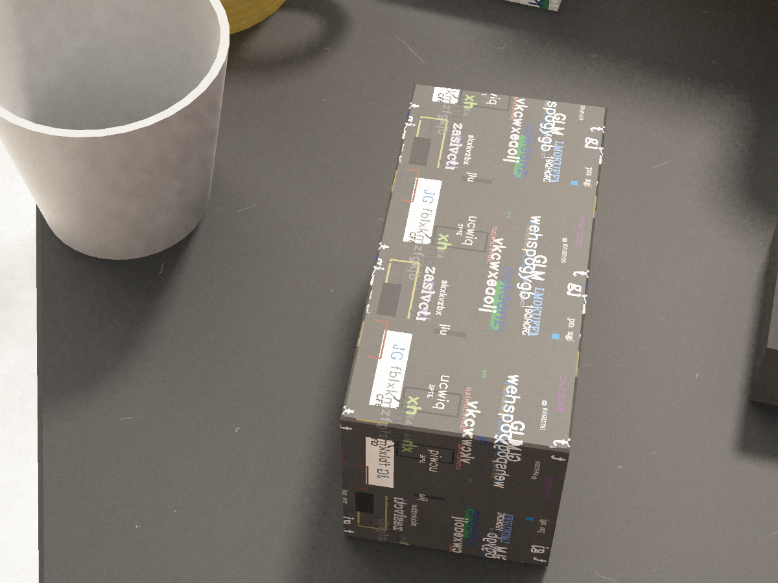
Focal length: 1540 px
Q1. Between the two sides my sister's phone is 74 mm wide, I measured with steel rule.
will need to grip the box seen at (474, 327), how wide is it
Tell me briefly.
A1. I'd say 62 mm.

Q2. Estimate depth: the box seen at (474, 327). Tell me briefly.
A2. Roughly 437 mm.

